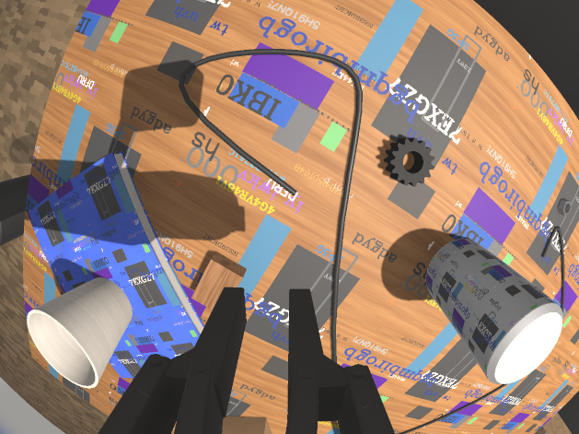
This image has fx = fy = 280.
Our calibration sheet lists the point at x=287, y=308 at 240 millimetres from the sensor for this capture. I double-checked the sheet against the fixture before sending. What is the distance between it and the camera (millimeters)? 240 millimetres
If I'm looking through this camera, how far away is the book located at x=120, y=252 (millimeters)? 218 millimetres
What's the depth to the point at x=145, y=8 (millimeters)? 171 millimetres
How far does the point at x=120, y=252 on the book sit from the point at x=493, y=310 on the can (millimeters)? 288 millimetres
